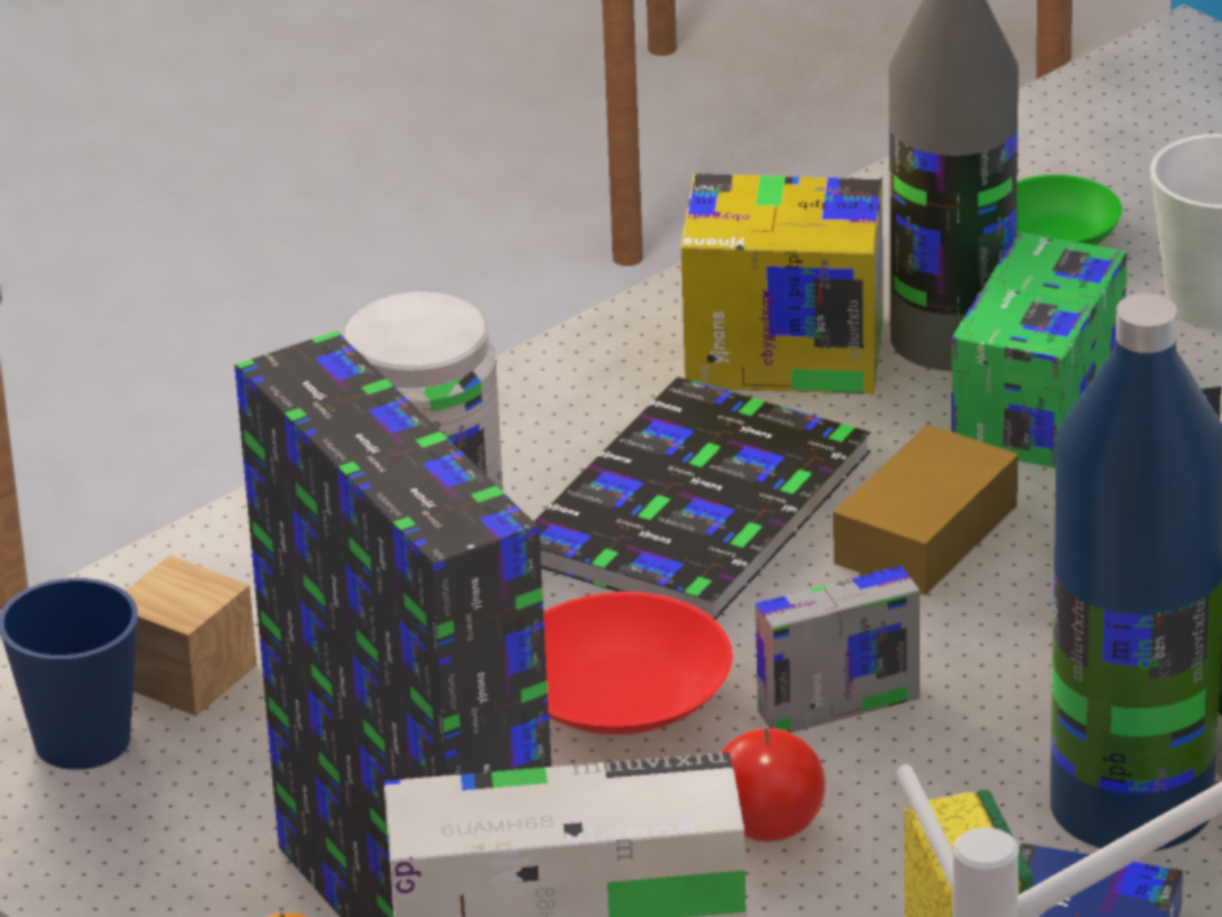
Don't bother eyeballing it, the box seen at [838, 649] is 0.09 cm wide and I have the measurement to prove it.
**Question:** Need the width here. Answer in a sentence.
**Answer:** I think there's been a mix-up: it looks like 0.09 m, not 0.09 cm.

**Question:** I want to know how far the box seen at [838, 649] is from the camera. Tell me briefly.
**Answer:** Approximately 2.8 m.

